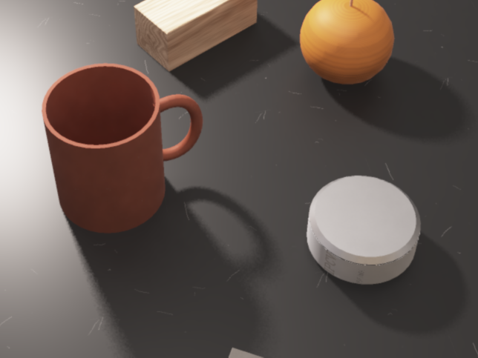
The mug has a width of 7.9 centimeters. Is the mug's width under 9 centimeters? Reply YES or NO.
YES
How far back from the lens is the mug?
51.4 centimeters
